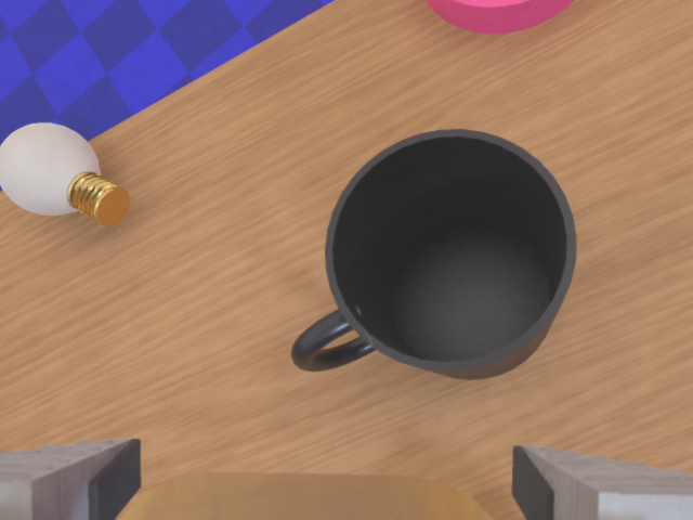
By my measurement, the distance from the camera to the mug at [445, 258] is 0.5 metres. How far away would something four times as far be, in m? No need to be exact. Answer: 2 metres
